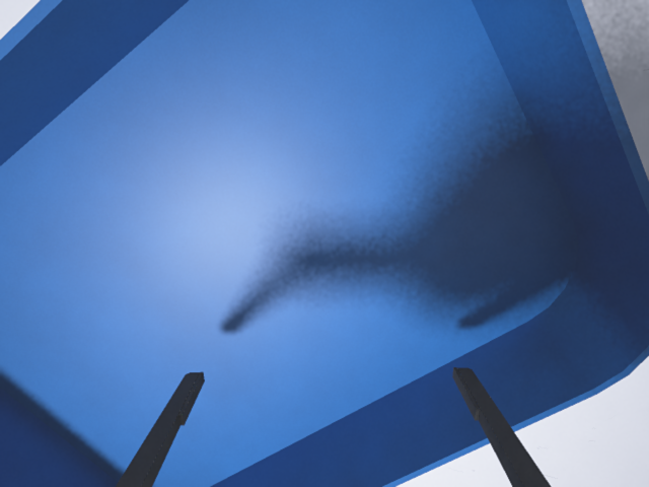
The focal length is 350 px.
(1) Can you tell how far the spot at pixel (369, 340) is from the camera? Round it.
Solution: About 7 in
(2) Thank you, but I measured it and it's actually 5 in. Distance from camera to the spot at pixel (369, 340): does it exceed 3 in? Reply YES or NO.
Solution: YES
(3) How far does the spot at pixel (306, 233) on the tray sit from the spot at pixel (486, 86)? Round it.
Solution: About 3 in
